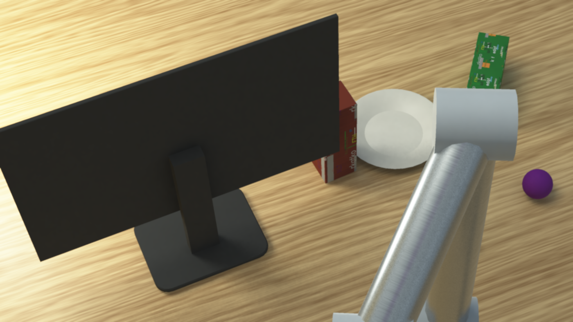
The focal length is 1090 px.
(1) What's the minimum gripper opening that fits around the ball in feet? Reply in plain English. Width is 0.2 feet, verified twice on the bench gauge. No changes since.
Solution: That's given as 0.2 feet.
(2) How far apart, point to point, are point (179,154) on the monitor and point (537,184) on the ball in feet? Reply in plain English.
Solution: Straight line: 2.5 feet.
